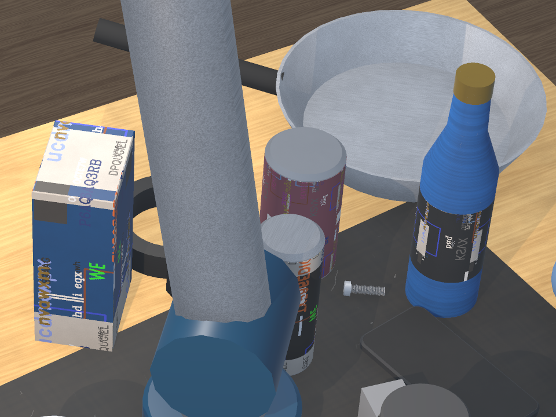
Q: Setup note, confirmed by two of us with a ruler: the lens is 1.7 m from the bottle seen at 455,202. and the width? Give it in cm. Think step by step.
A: Distance = 170.0 cm (given)
Edge pixels: (419, 183), (494, 196)
Apparent span = sqrt((494 - 419)**2 + (196 - 183)**2) = 76 px
Focal length ~ 2150 px
Physical span = distance * apparent span / focal length = 170.0 * 76 / 2150 = 6.0 cm
